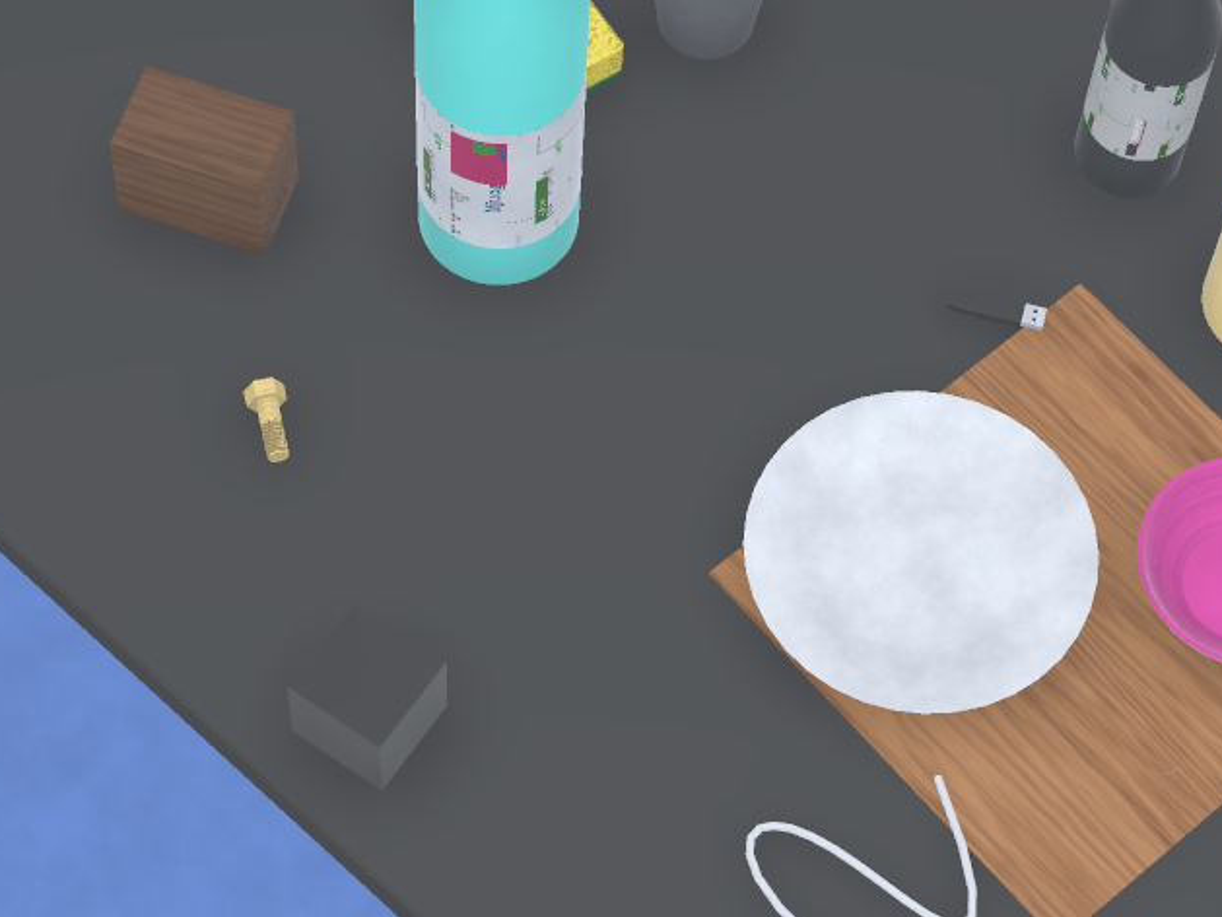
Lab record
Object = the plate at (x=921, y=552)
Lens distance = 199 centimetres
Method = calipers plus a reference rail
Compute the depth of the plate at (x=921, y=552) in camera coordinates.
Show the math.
Distance from the camera = 199.0 cm, as given
Answer: 199.0 cm
